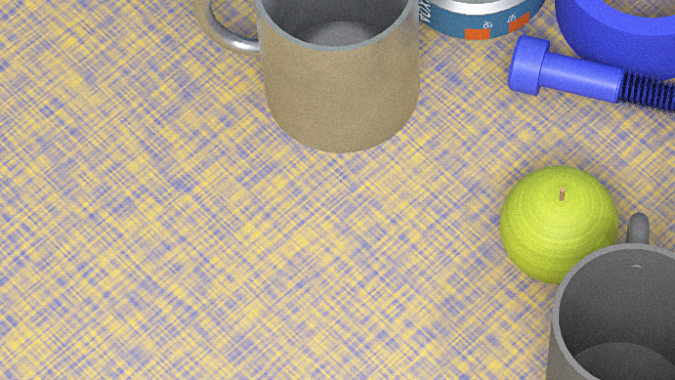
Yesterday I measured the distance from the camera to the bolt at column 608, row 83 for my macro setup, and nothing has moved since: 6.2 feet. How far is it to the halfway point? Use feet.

3.1

